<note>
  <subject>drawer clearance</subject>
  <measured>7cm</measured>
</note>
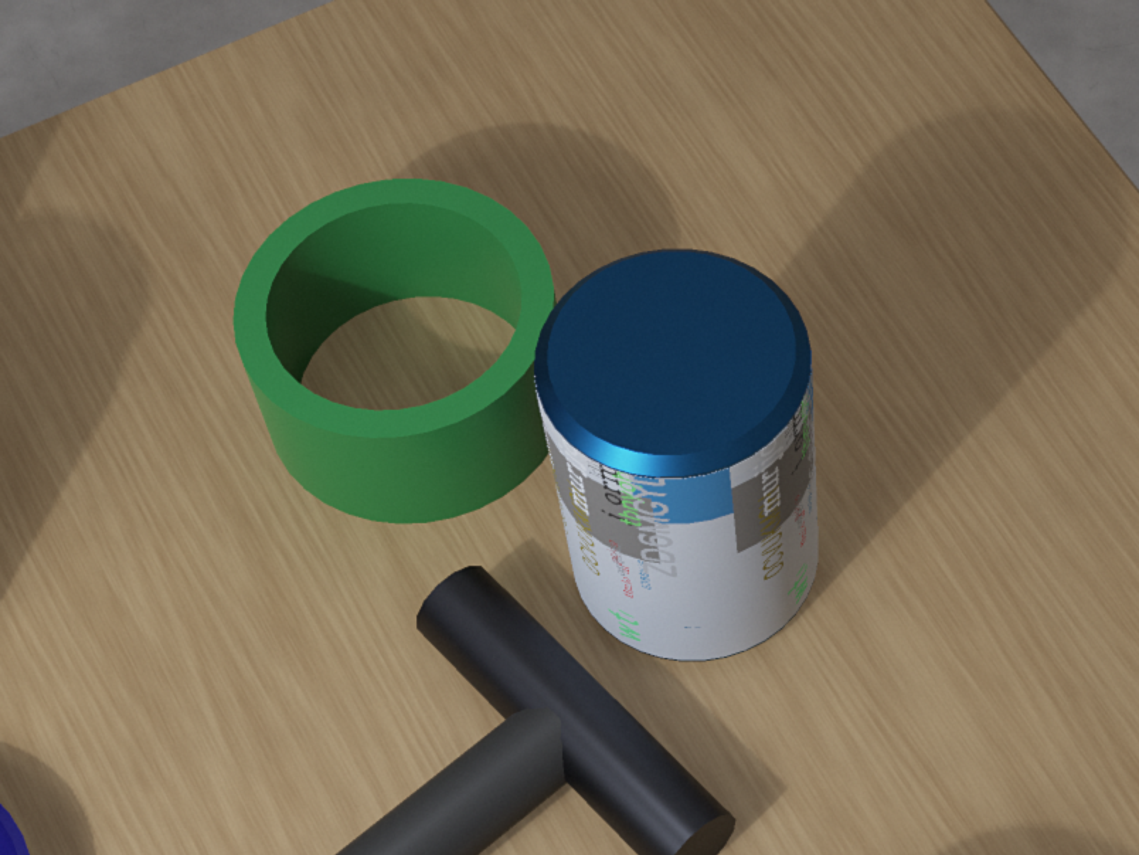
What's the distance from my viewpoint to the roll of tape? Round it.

79cm

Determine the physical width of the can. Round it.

7cm

